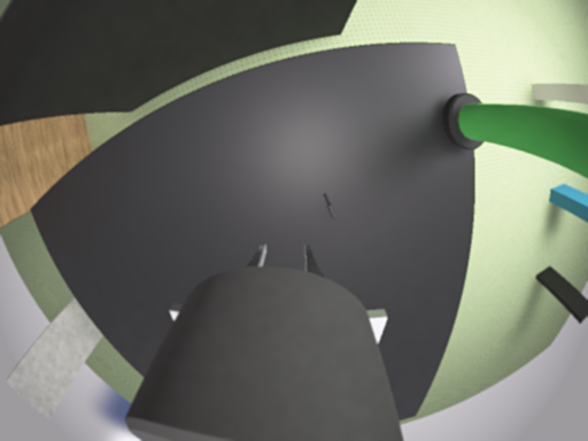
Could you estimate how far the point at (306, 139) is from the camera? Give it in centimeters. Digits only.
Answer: 29.5
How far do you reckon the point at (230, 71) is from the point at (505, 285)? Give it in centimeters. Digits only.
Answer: 244
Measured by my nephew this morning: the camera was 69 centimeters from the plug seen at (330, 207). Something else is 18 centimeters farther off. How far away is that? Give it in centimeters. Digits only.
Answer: 87
